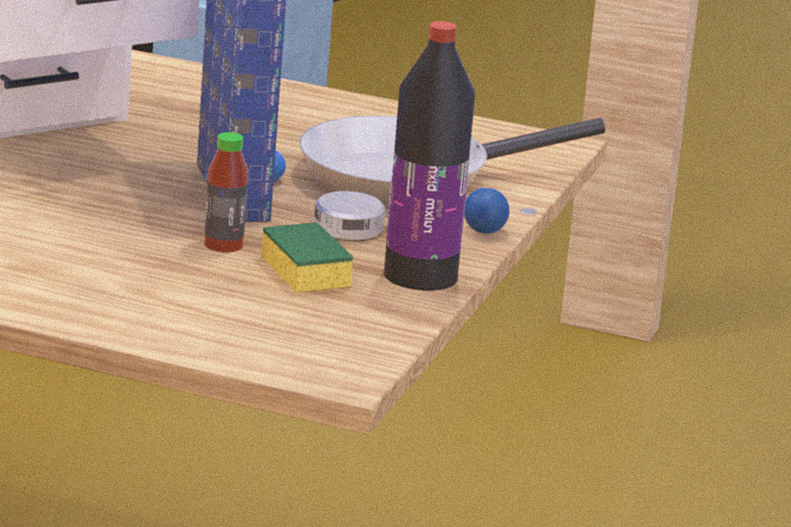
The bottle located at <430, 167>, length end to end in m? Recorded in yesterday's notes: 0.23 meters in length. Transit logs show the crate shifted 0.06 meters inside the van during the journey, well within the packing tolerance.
0.23
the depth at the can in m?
2.47
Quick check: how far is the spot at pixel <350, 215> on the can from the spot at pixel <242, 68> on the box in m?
0.16
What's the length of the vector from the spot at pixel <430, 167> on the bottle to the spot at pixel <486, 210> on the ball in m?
0.16
